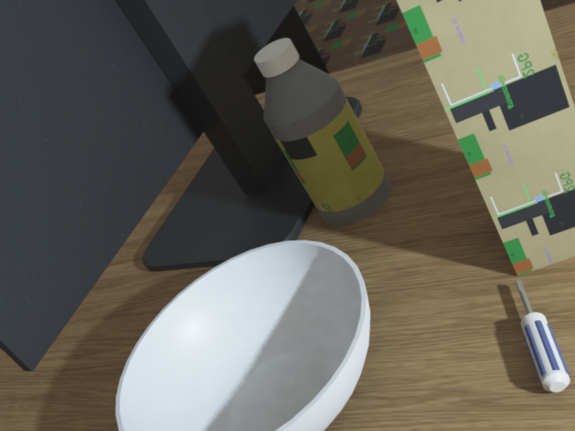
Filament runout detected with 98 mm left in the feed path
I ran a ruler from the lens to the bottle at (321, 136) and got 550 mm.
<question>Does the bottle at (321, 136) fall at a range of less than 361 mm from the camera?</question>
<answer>No</answer>
